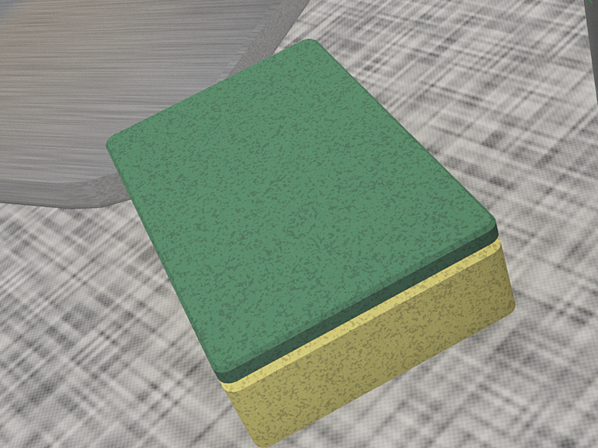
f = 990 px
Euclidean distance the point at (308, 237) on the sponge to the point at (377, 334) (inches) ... 1.2
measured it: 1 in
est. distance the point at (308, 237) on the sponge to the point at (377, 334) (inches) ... 1
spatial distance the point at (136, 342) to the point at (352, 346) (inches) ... 2.6
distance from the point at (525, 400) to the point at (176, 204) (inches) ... 3.5
